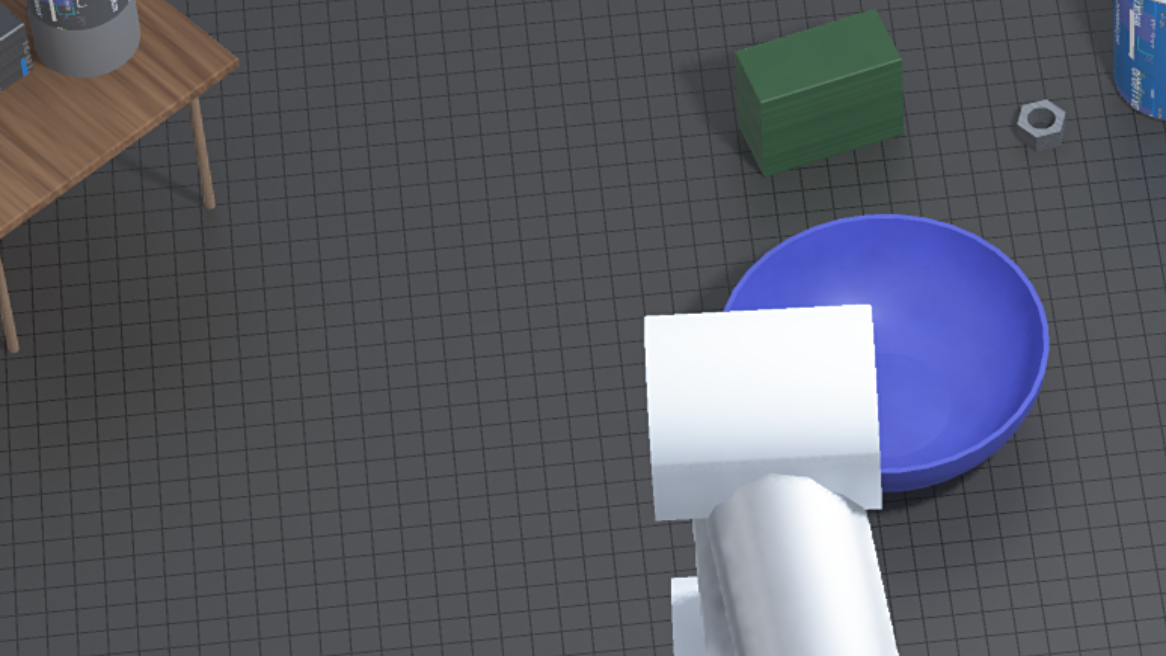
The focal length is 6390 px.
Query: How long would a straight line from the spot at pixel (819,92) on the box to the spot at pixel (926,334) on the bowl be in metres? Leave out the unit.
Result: 0.16
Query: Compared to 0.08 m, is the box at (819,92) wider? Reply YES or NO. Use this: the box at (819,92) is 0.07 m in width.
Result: NO.
